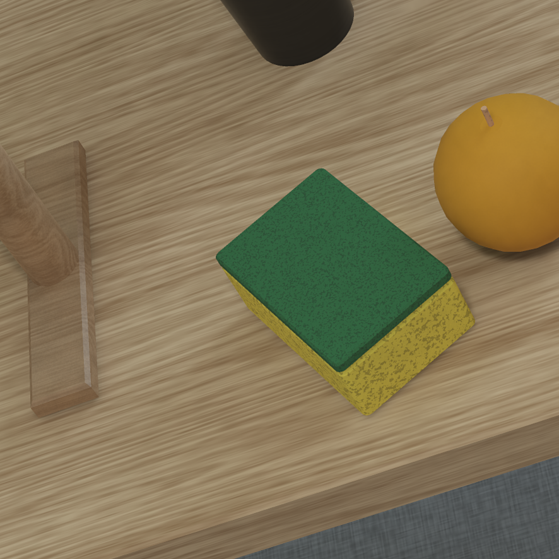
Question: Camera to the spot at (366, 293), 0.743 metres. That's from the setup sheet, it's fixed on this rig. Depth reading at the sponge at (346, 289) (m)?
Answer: 0.748 metres.

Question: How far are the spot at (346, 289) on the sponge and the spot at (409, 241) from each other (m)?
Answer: 0.029 metres.

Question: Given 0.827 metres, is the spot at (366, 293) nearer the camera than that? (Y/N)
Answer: Y.

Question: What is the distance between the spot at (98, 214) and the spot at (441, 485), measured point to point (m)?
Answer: 0.213 metres.

